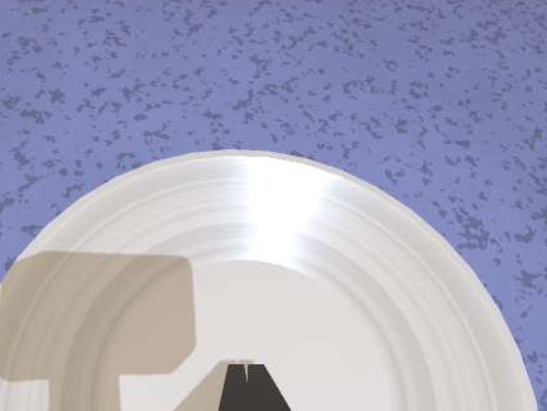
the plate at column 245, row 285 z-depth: 164 mm
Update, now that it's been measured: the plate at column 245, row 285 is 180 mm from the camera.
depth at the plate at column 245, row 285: 180 mm
